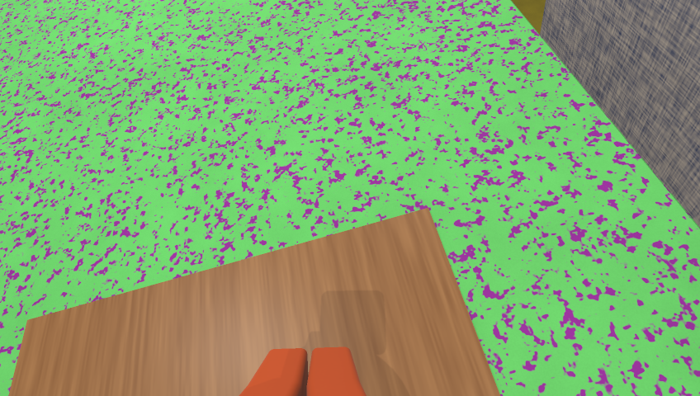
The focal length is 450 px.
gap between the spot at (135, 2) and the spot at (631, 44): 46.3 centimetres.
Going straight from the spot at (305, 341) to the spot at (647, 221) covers 13.6 centimetres.
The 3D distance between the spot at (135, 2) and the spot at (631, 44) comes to 46.3 centimetres.
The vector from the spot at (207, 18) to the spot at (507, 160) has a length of 23.2 centimetres.
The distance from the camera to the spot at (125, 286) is 19.7 centimetres.
